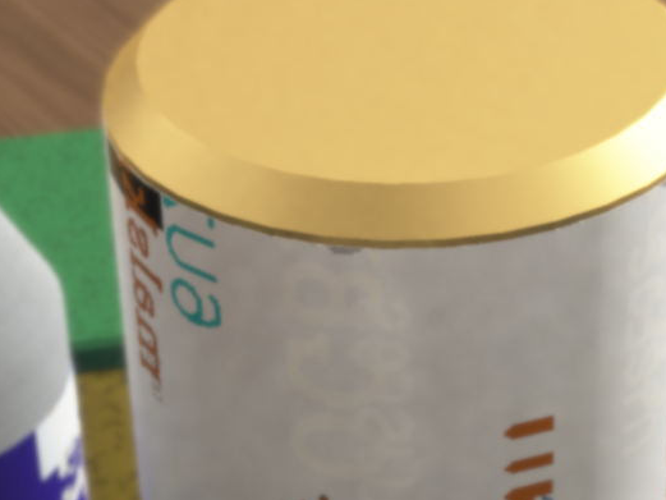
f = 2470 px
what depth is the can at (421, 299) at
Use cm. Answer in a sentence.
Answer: The can at (421, 299) has a depth from the camera of 24.2 cm.
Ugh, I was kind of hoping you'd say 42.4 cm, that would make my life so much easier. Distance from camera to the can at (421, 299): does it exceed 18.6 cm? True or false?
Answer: true
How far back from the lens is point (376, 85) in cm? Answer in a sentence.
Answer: Point (376, 85) has a depth from the camera of 25.7 cm.
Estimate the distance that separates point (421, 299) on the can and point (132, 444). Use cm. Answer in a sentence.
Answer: The 3D distance between point (421, 299) on the can and point (132, 444) comes to 14.1 cm.
